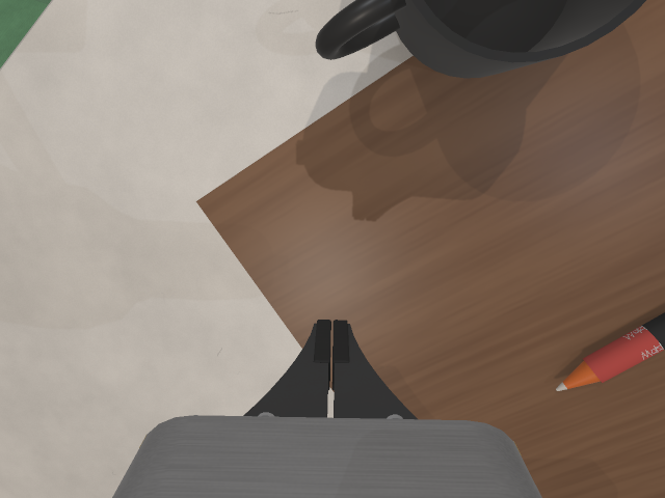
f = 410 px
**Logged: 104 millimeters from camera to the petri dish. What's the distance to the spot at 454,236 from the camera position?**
239 millimeters

